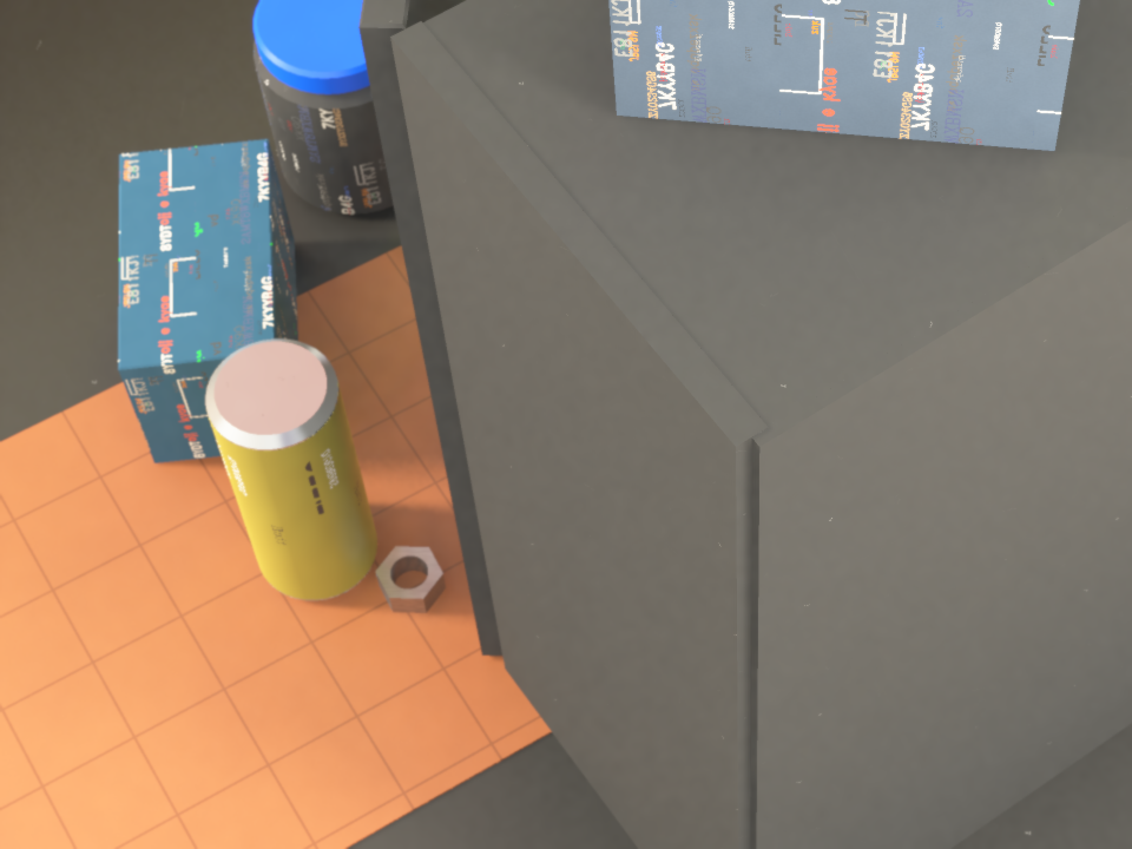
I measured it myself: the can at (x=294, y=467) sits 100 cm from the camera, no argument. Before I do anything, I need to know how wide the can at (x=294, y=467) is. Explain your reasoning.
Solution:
Distance from the camera ≈ 100.0 cm (as stated)
Endpoints: (234, 489), (354, 449)
Size in the image = √((354 − 234)² + (489 − 449)²) = 126 px
Focal length ≈ 2490 px
Actual size = distance from the camera × size in the image / focal length = 100.0 × 126 / 2490 = 5.1 cm
